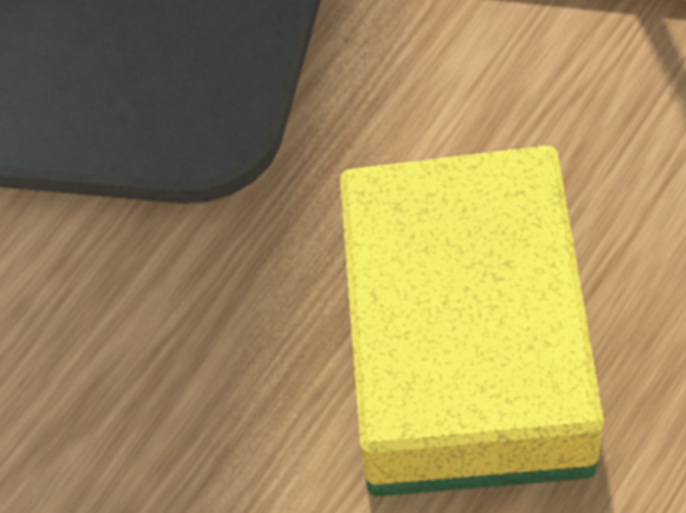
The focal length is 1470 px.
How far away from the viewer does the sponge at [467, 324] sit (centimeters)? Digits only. 37
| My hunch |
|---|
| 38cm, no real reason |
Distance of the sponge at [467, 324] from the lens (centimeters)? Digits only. 37
